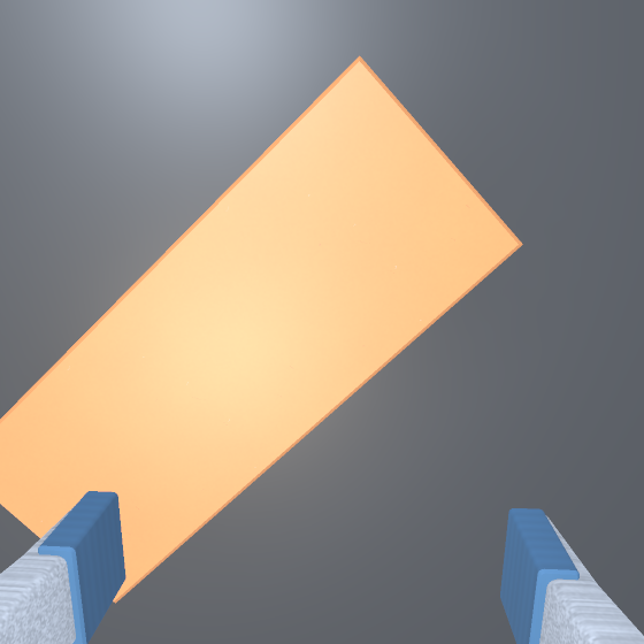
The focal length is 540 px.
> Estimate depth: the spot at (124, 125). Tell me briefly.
It's roughly 0.148 m from the lens.
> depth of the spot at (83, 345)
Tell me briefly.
0.124 m.
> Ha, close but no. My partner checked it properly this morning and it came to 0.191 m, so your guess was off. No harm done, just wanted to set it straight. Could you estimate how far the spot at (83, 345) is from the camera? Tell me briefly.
It's 0.191 m away.
